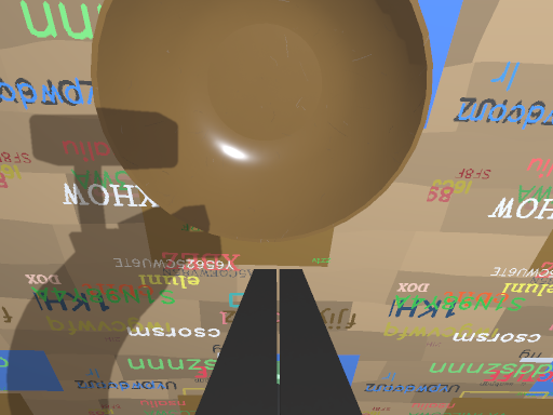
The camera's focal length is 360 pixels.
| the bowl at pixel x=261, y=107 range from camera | 24.8 centimeters |
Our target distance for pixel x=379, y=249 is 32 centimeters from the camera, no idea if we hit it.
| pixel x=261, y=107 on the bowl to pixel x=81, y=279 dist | 24 centimeters |
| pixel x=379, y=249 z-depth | 32.6 centimeters |
